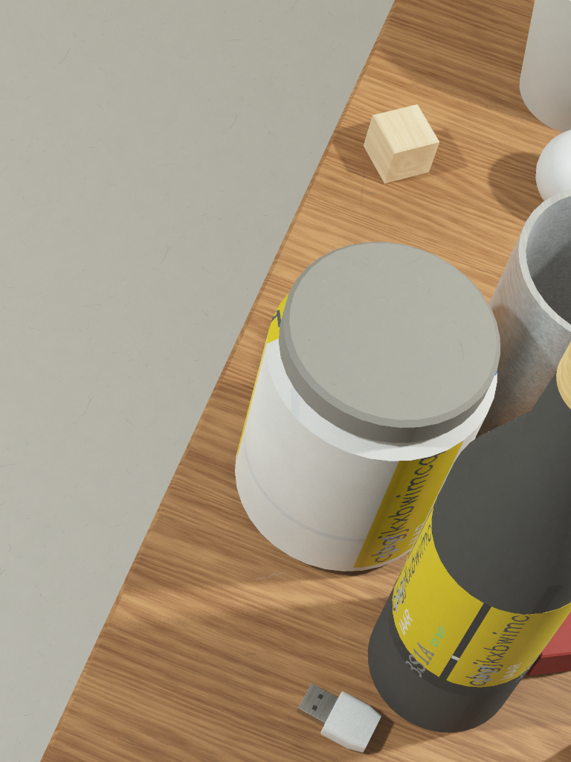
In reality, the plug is 1.8 centimetres wide.
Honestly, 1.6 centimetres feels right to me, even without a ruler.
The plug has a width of 1.8 centimetres.
